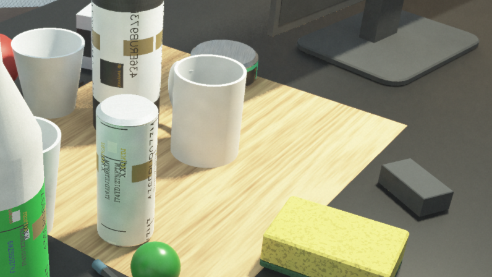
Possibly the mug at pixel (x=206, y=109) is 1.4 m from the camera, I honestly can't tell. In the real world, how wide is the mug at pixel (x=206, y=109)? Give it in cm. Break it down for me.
Depth ≈ 82.7 cm
Edges: (172, 107), (241, 114)
Apparent size = √((241 - 172)² + (114 - 107)²) = 69 px
Focal length ≈ 800 px
True size = depth · apparent size / focal length = 82.7 · 69 / 800 = 7.1 cm
